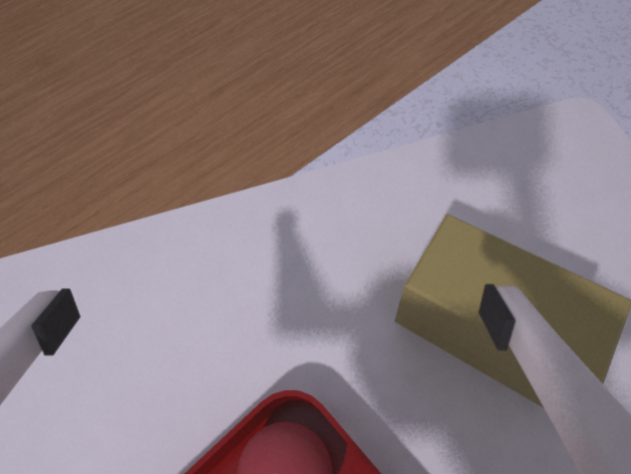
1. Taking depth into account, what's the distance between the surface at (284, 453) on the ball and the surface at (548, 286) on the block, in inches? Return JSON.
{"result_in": 5.2}
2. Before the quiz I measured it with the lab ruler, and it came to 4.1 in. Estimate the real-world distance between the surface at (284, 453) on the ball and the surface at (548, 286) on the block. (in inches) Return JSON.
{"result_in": 4.1}
